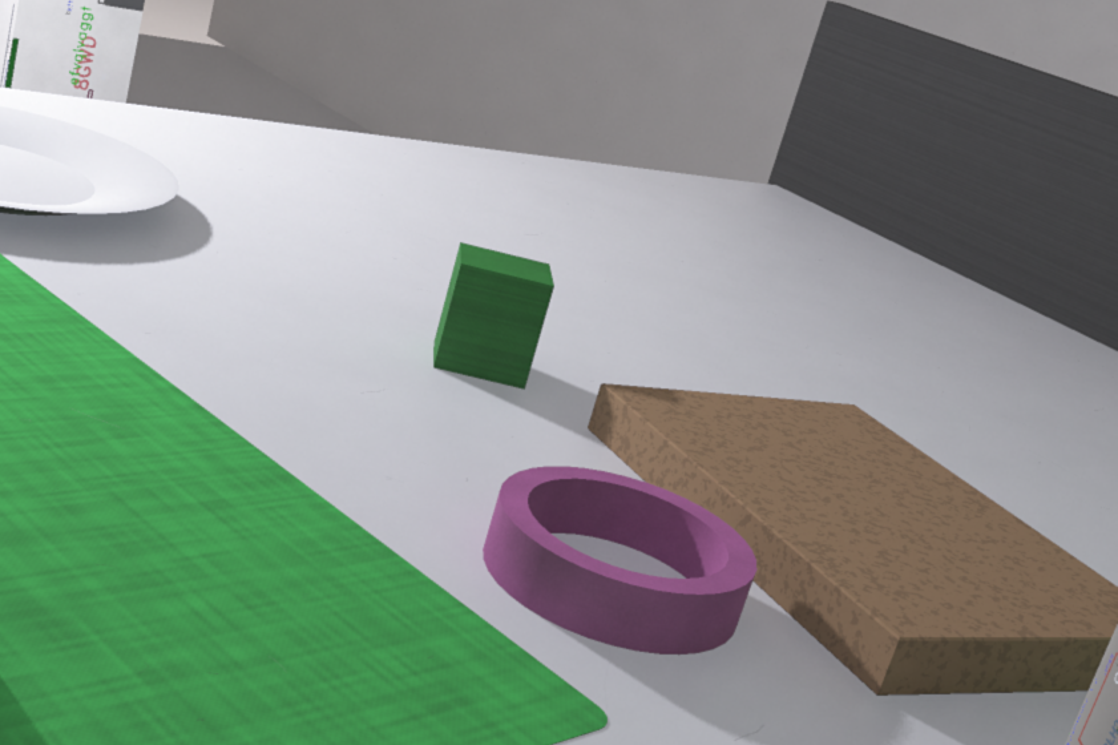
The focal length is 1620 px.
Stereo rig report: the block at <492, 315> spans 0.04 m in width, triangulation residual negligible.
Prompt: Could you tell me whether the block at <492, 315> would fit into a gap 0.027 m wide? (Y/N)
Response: N

